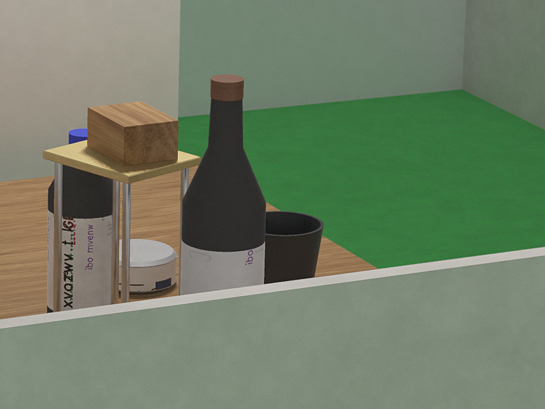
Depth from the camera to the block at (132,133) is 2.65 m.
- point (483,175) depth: 6.17 m
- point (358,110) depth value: 6.61 m
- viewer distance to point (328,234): 5.76 m
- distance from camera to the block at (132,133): 2.65 m
